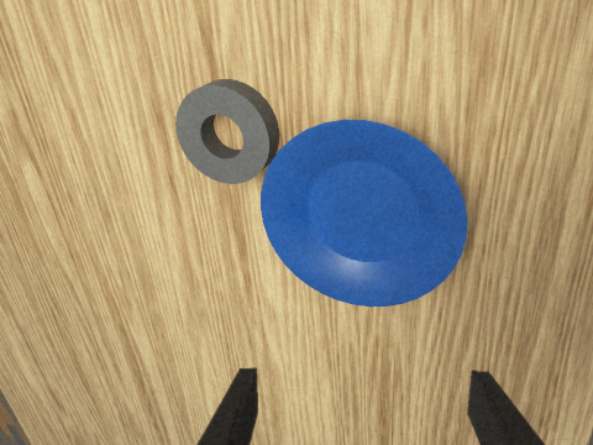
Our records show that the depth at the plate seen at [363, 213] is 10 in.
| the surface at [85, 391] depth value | 17.5 in |
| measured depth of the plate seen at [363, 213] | 10 in |
